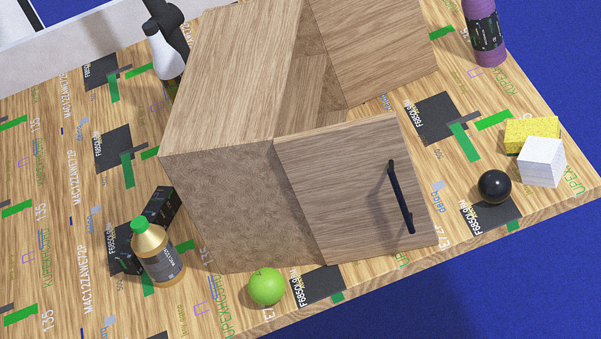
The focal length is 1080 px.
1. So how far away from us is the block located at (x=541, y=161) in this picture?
Somewhere near 5.7 feet.
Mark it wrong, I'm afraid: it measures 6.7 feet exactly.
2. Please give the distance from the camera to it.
No need to estimate: it's 6.7 feet.
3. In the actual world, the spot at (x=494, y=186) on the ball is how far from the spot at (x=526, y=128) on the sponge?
0.6 feet
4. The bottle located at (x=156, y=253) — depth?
Depth: 7.1 feet.
